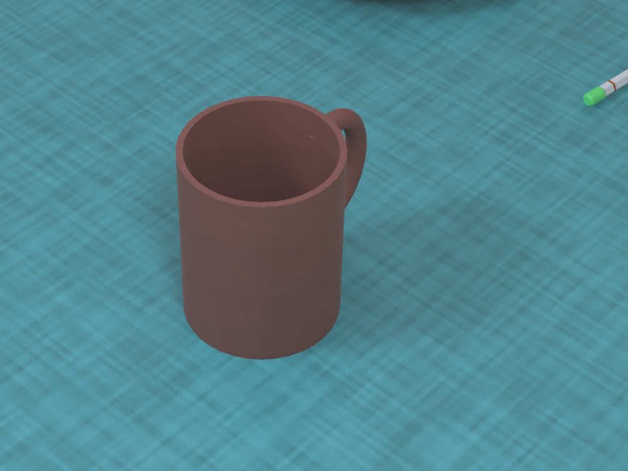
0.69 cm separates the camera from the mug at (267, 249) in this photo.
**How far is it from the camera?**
It looks closer to 0.687 m, so I'd double-check that 0.69 cm.

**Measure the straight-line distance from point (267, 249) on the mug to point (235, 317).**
about 0.045 m

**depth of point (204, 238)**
about 0.694 m

